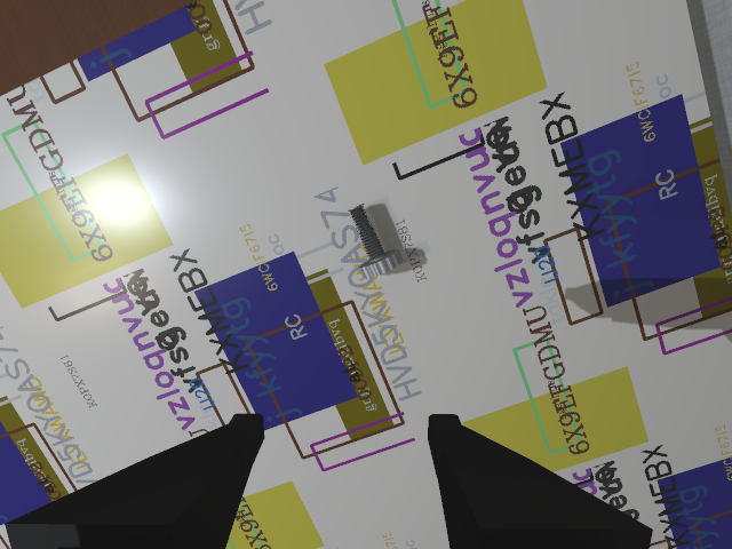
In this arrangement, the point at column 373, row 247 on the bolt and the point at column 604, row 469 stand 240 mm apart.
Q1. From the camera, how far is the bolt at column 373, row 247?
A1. roughly 217 mm

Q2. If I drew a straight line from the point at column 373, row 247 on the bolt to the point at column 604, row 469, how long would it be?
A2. 240 mm

